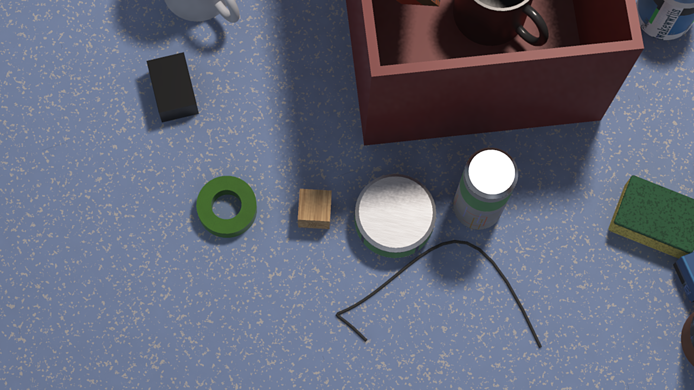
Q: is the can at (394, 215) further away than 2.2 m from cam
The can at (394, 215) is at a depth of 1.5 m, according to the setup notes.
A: No
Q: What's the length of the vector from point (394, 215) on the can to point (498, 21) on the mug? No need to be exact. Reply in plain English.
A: 0.2 m
